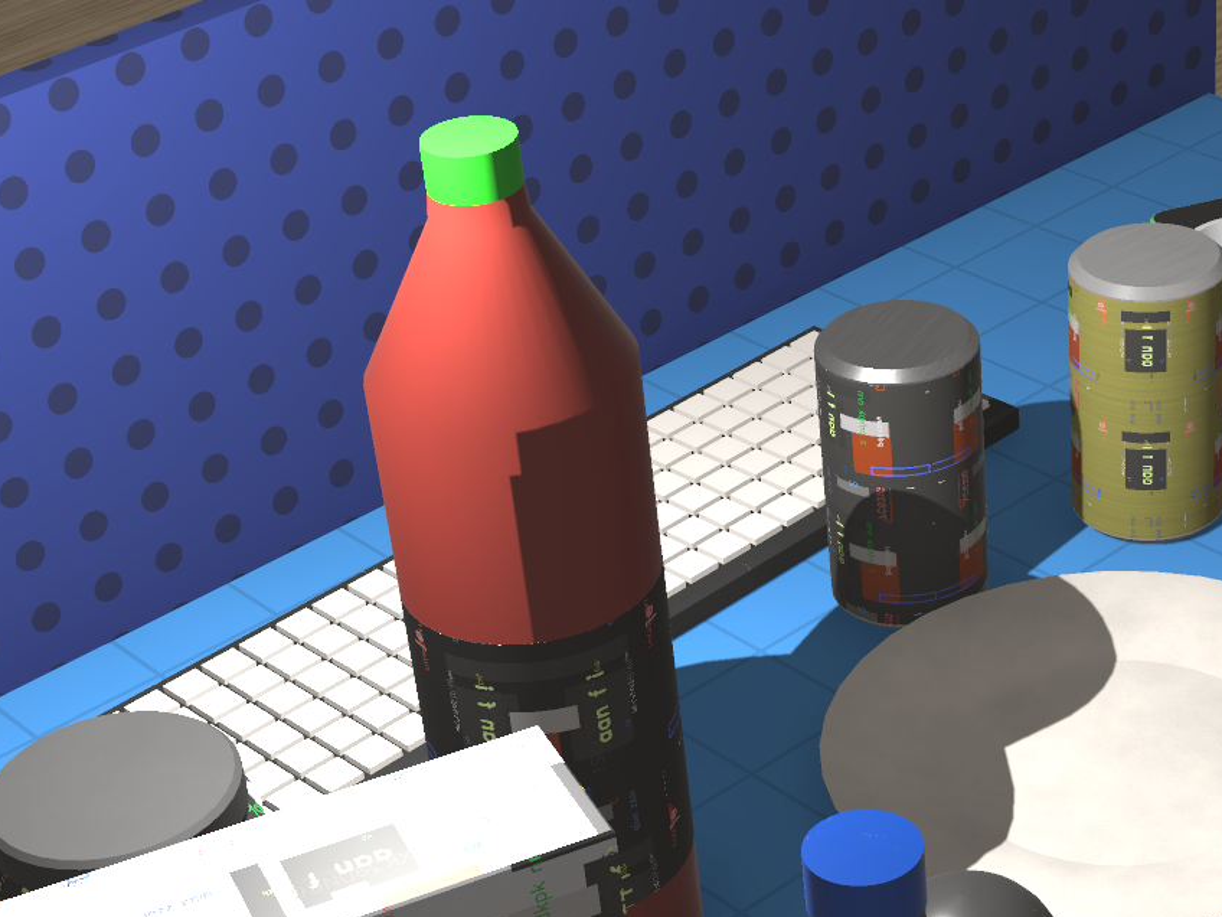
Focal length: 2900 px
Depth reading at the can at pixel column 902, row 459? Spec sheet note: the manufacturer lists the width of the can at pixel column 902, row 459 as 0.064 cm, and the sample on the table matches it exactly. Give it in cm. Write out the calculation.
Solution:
0.064 cm can't be right, so I'll go by the picture.
Physical size ≈ 6.4 cm
Endpoints: (824, 470), (983, 458)
Size in pixels = √((983 − 824)² + (470 − 458)²) = 159 px
Depth = focal length × physical size / size in pixels = 2900 × 6.4 / 159 = 116.7 cm
